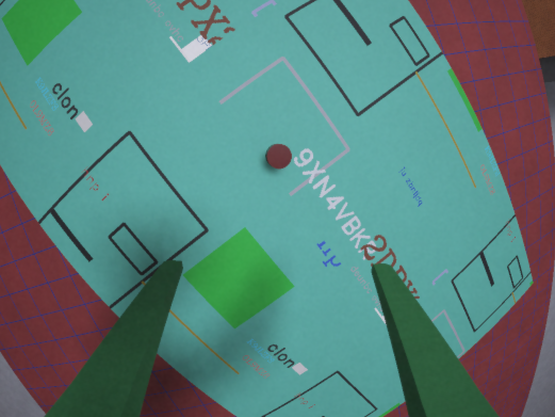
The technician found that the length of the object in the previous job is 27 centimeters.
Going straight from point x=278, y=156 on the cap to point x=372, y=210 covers 9 centimeters.
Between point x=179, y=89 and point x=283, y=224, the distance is 12.6 centimeters.
